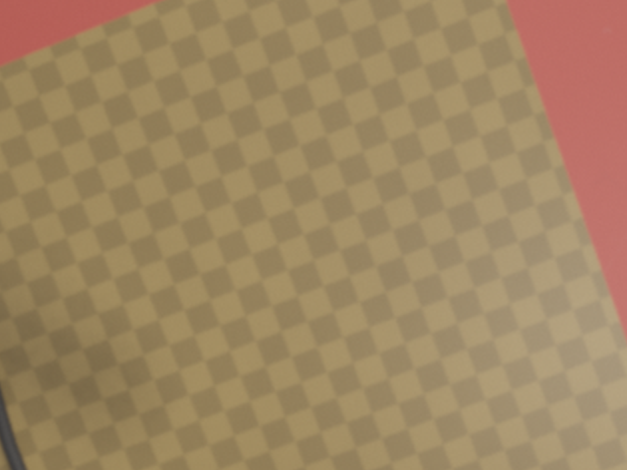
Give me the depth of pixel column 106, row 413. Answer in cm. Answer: 27.2
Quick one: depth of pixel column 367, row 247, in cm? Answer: 27.6
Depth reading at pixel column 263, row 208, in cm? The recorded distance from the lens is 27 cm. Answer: 27
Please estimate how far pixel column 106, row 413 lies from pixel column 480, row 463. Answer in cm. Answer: 12.8
